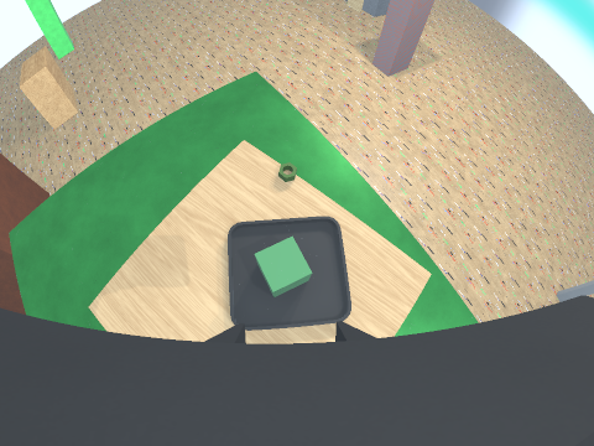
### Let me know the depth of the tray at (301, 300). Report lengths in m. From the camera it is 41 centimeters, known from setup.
0.41 m.

